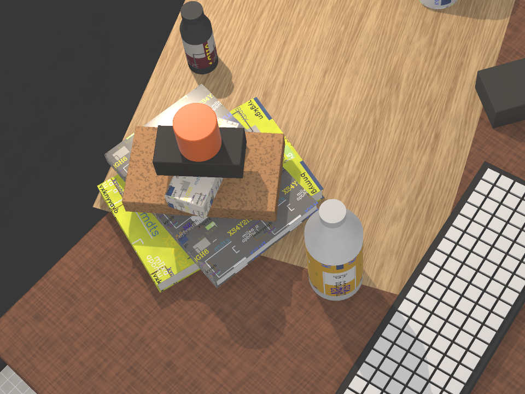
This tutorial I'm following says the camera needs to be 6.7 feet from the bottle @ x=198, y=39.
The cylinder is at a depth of 4.2 feet.
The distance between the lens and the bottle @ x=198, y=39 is 4.8 feet.
